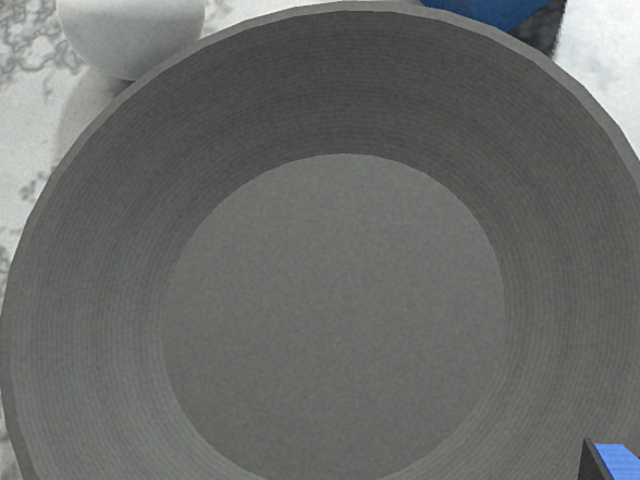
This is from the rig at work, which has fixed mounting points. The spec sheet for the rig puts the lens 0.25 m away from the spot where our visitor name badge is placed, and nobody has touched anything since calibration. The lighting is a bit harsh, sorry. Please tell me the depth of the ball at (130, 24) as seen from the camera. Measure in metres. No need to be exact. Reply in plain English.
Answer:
I'd estimate 0.21 m.
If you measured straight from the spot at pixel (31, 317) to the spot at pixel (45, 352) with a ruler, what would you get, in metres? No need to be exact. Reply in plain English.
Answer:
It's about 0.01 m.
